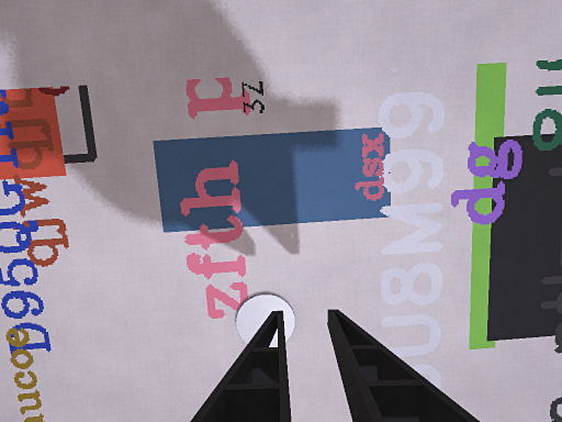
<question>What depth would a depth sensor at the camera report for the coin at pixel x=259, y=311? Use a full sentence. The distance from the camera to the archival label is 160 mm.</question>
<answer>Along the camera's viewing axis, the coin at pixel x=259, y=311 is 174 mm out.</answer>
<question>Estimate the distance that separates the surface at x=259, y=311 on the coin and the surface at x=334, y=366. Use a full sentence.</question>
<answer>The segment joining the surface at x=259, y=311 on the coin and the surface at x=334, y=366 has a length of 43 mm.</answer>
